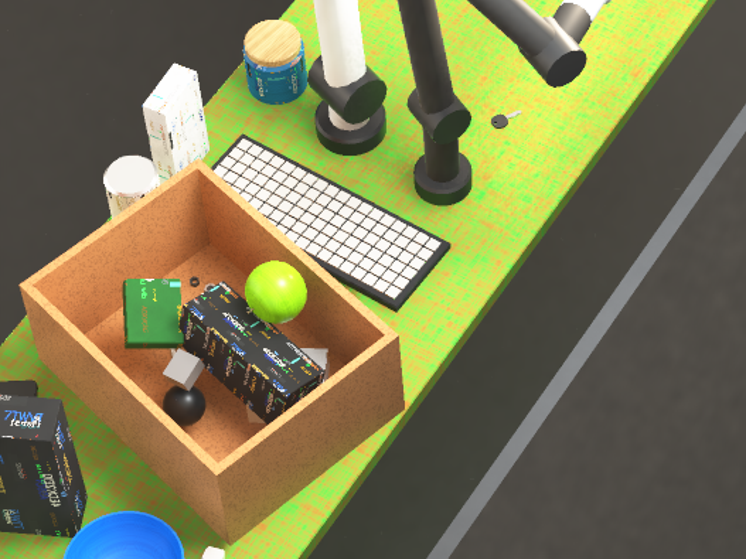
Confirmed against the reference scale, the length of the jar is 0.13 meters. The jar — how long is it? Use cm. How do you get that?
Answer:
Physical span = 13.0 cm (given)
There's nothing to calculate: the length is 13.0 cm.
